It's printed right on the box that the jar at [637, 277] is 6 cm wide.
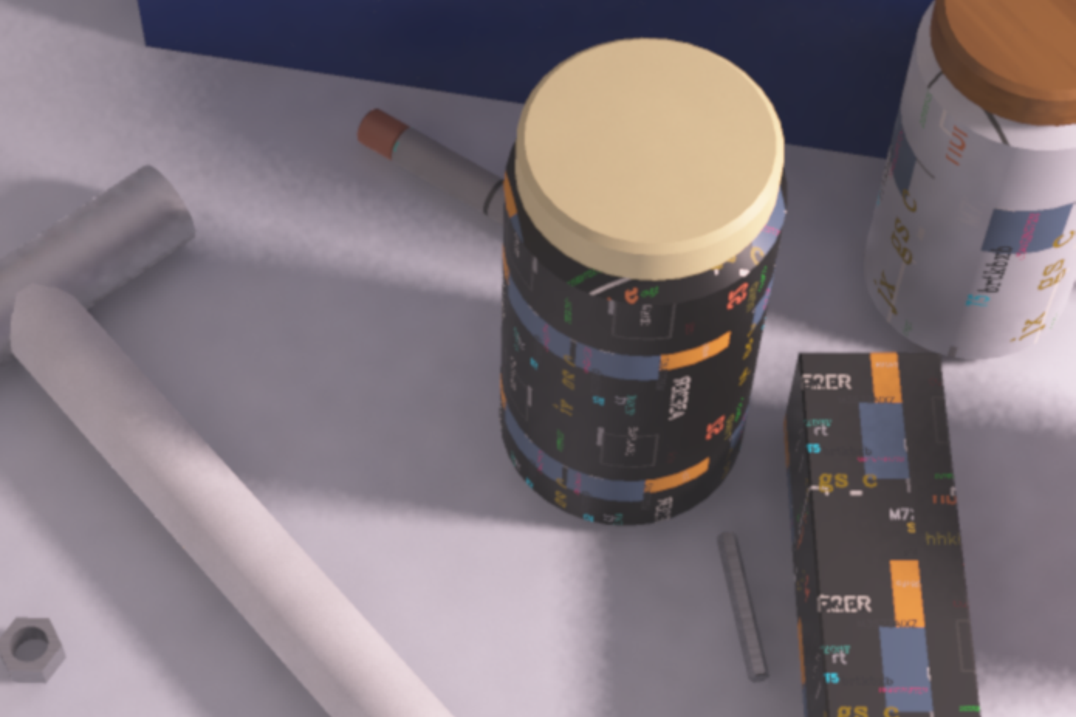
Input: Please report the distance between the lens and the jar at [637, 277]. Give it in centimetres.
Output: 52 cm
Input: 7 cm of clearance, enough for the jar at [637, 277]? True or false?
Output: true
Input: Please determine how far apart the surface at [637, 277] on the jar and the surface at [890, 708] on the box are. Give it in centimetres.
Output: 12 cm
